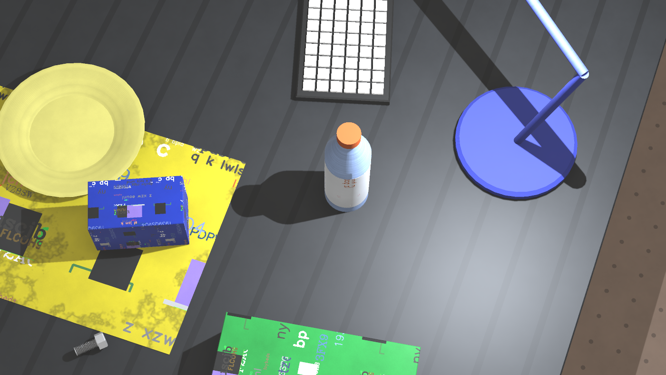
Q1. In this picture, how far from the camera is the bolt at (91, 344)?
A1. ~1.6 m

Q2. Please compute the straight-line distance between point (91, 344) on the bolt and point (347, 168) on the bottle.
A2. ~0.4 m

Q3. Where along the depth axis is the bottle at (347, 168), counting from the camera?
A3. ~1.6 m

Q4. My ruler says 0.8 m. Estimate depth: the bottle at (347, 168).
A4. 0.8 m

